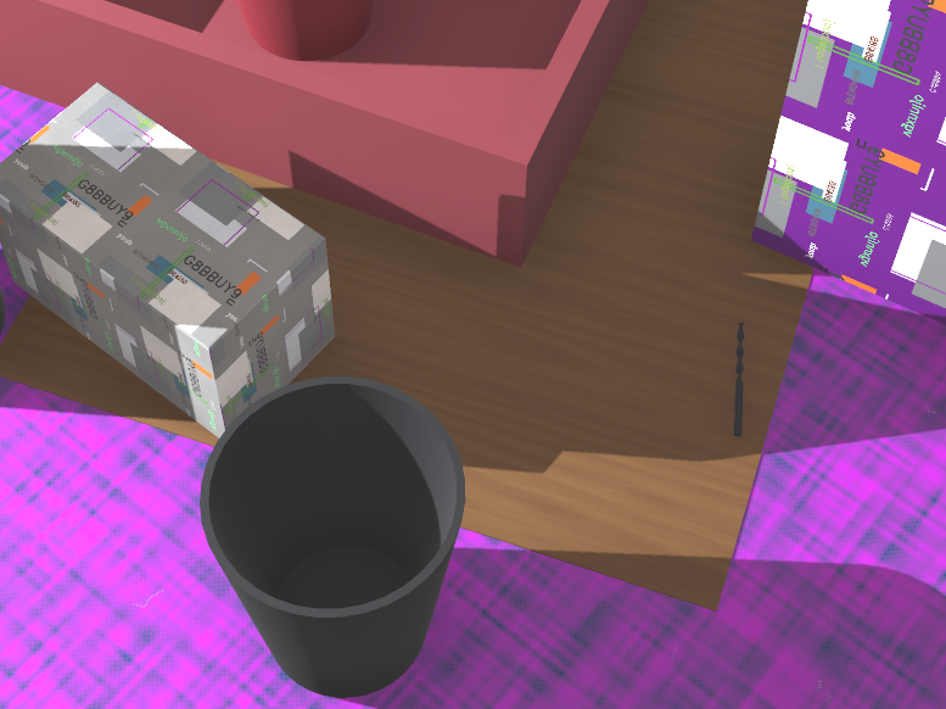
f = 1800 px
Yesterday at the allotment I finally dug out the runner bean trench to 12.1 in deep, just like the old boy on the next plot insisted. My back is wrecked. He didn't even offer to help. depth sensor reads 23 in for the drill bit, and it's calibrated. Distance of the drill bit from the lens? 23 in
